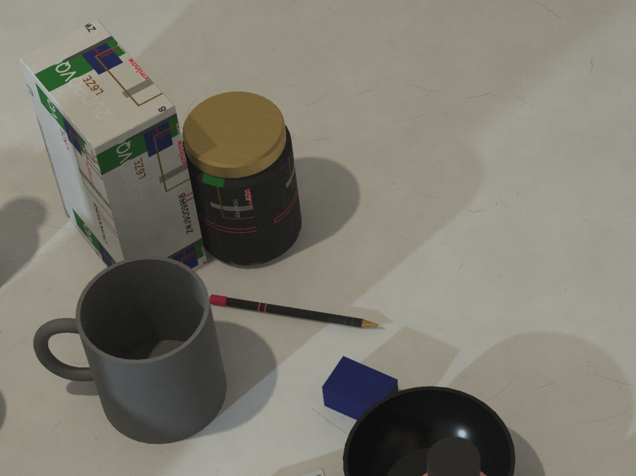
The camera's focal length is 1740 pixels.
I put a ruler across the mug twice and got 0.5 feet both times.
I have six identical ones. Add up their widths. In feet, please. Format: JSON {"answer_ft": 3}
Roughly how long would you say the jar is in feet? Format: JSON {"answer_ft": 0.5}
